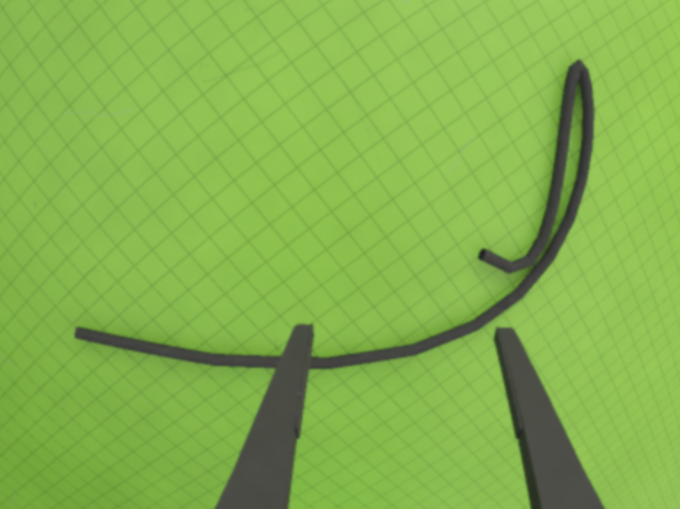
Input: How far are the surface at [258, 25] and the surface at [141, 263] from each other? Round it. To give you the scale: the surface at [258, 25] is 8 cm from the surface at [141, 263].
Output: 8 cm
